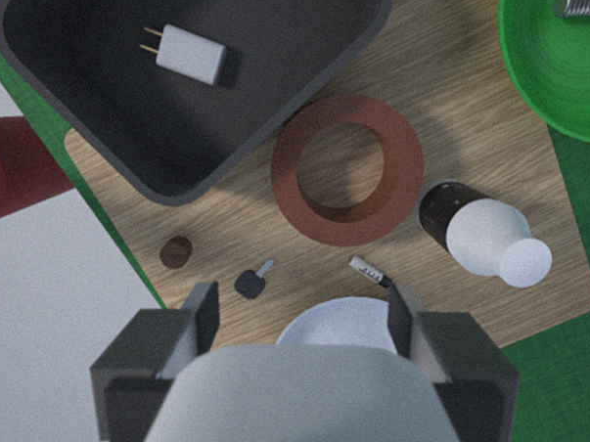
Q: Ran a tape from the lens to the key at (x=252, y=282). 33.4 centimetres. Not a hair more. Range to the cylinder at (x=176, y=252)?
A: 31 centimetres.
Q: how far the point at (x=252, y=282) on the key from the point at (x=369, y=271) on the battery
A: 9.4 centimetres.
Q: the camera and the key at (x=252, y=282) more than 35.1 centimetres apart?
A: No.
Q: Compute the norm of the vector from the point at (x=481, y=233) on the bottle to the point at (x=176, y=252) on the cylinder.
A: 21 centimetres.
